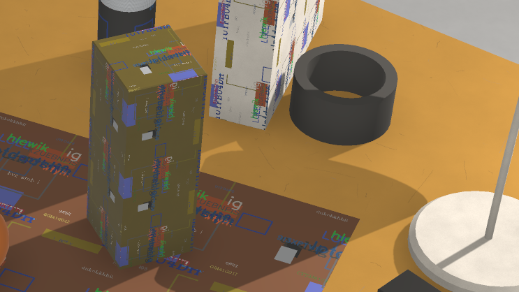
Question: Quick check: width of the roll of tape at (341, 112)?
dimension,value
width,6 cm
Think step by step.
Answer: Physical size ≈ 6.0 cm (from the question)
Answer: 6.0 cm
